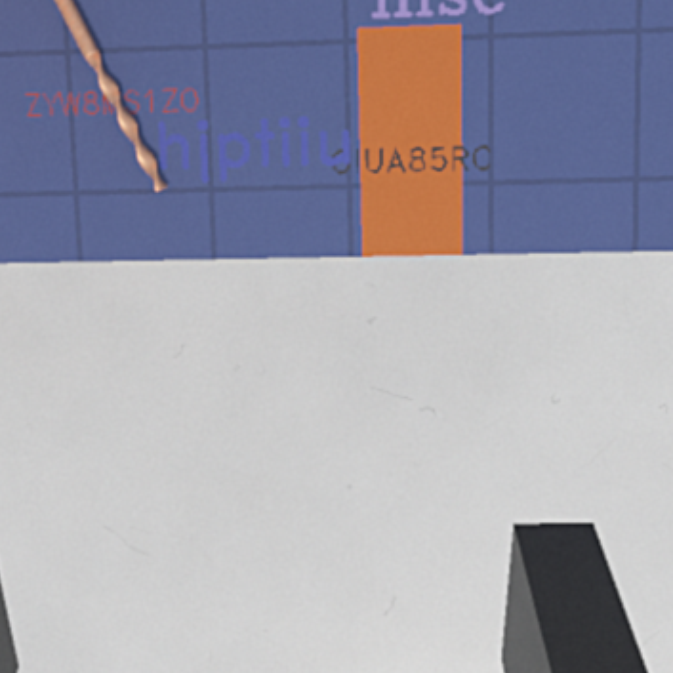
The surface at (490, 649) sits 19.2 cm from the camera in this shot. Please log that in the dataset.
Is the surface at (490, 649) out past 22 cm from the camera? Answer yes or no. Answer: no
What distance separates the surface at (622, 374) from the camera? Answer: 18.2 cm
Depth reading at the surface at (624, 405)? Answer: 18.3 cm
